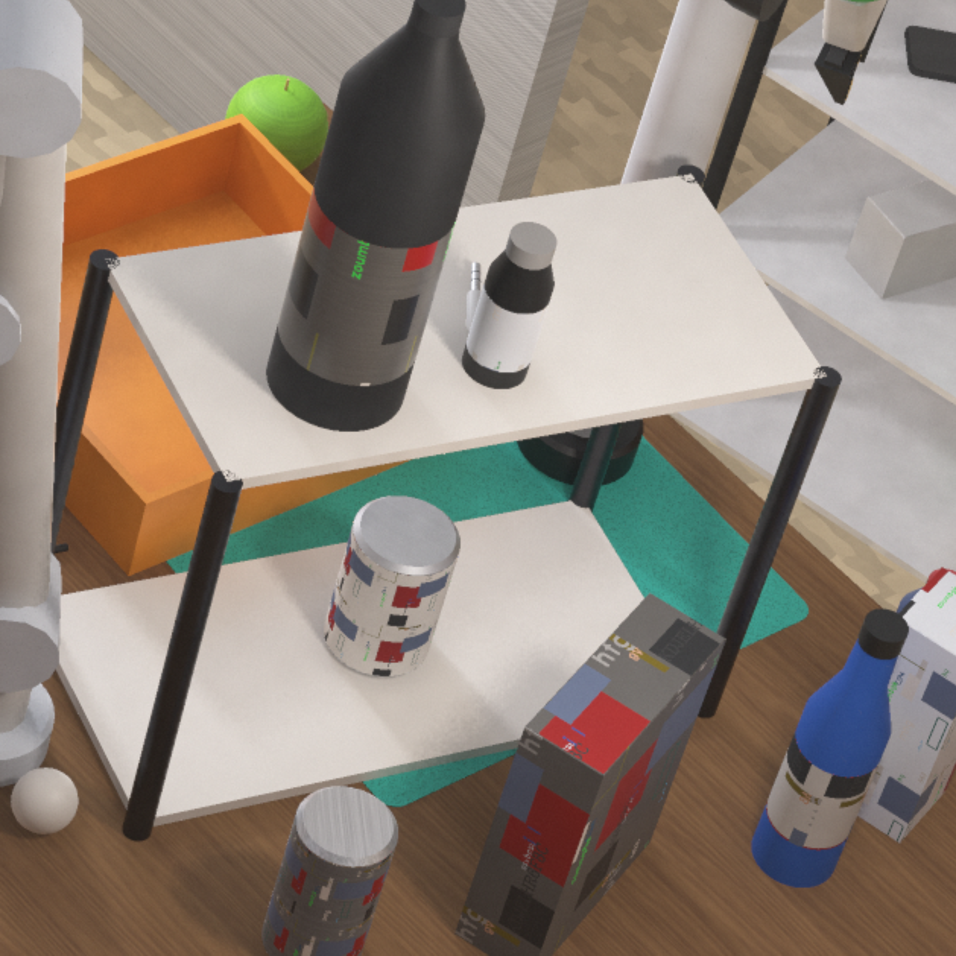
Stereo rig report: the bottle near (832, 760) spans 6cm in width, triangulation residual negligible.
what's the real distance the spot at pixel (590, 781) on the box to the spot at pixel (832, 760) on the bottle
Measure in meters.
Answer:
0.23 metres
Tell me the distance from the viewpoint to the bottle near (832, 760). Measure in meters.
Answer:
3.05 metres
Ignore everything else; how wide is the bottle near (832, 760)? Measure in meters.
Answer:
0.06 metres
